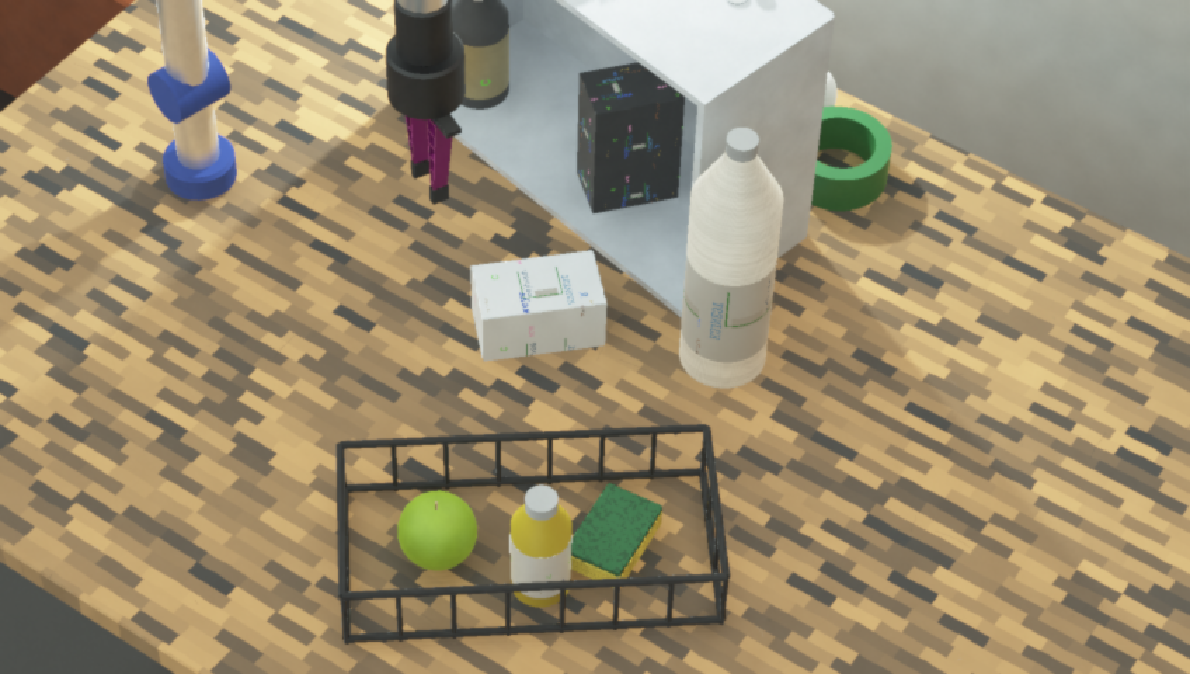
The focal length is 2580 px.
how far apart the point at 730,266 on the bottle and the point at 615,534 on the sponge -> approximately 0.9 feet
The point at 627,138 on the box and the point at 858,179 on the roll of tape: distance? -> approximately 0.8 feet
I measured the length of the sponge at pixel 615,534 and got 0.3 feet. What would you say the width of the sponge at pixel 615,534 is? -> approximately 0.2 feet
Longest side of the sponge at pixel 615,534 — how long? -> 0.3 feet
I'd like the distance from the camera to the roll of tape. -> approximately 8.5 feet
